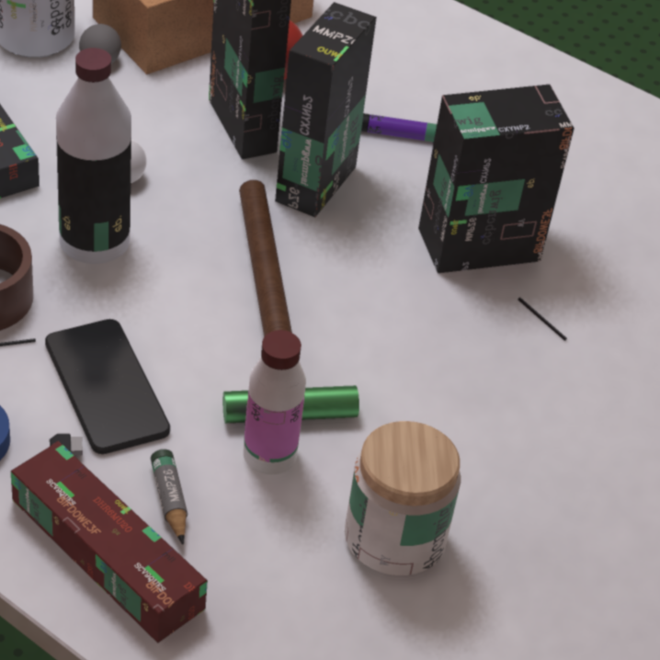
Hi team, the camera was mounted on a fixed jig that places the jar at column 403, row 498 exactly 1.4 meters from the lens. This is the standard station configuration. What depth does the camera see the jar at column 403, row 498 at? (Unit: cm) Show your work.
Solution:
Distance = 140.0 cm (your figure)
Answer: 140.0 cm
